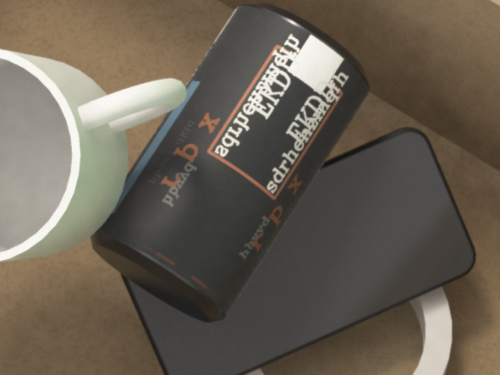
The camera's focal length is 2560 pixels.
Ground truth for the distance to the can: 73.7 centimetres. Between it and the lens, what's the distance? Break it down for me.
Depth ≈ 73.7 cm (given)
No estimate is needed, so the answer is 73.7 cm.
